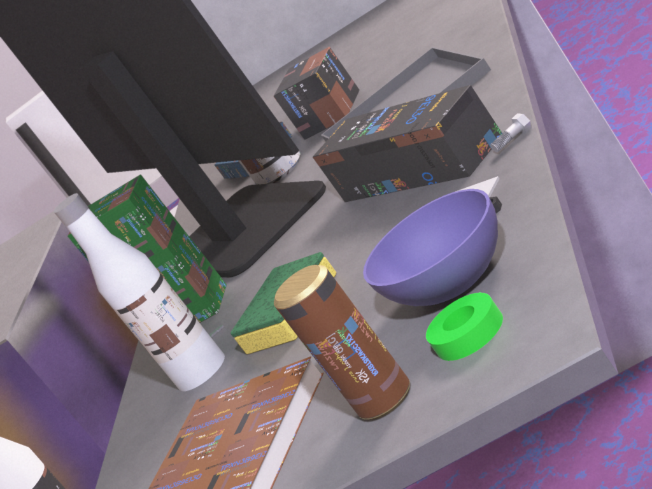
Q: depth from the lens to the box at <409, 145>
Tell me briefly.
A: 61.5 in, roughly.
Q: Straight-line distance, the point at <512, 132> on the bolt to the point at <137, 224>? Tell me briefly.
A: It comes to 16.5 in.
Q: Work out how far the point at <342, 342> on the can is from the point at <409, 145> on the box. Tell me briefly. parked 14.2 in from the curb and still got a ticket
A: approx 16.3 in
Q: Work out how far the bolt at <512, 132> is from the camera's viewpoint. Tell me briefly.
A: Maybe 60.6 in.
